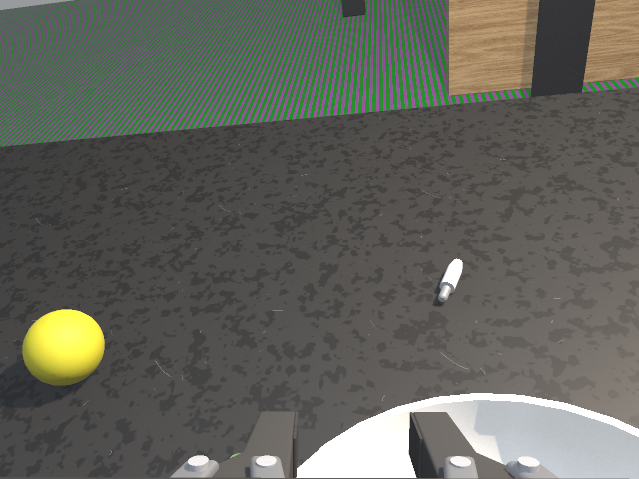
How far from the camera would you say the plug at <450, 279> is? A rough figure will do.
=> Approx. 13 in
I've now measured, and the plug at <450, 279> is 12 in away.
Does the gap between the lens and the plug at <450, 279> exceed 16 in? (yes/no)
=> No
